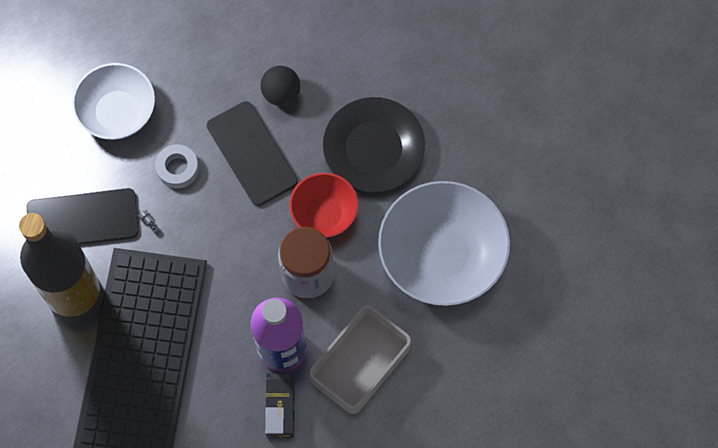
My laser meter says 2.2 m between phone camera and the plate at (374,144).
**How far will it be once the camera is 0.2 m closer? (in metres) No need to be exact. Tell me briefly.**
It works out to 2 m.

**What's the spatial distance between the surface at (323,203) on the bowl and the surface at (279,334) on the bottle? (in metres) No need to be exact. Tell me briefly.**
It comes to 0.3 m.

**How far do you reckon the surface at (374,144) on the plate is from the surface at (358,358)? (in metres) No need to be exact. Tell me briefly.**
I get 0.3 m.

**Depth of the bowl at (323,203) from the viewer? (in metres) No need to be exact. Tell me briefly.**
It's 2.2 m away.

